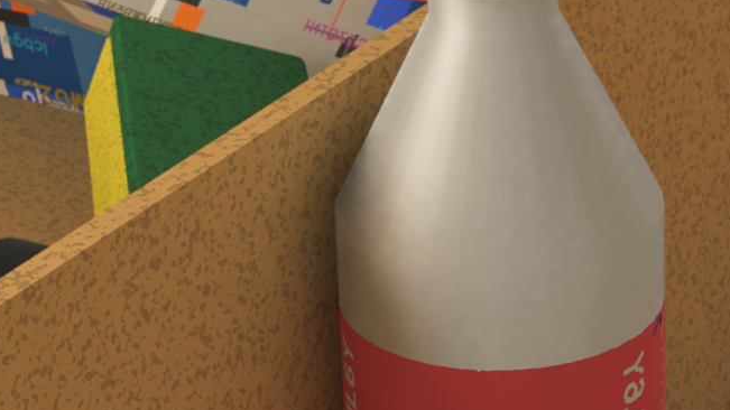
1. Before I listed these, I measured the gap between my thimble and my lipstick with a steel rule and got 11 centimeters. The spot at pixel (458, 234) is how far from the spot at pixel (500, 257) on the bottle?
around 0.9 centimeters
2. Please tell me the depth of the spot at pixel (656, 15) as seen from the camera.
around 78.3 centimeters
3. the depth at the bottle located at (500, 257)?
around 62.7 centimeters
